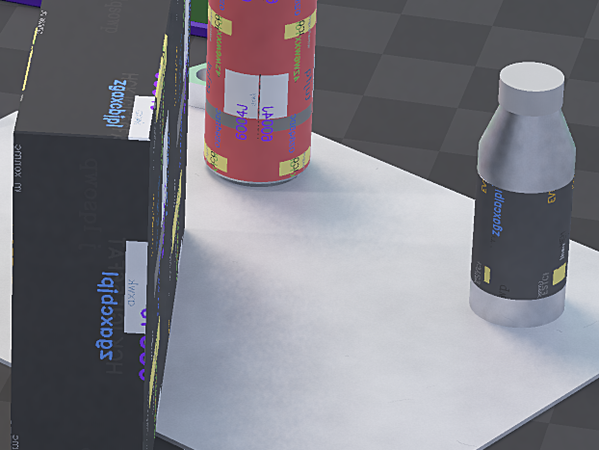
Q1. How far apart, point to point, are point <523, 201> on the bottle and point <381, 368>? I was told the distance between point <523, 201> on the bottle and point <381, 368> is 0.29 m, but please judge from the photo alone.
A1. 0.1 m

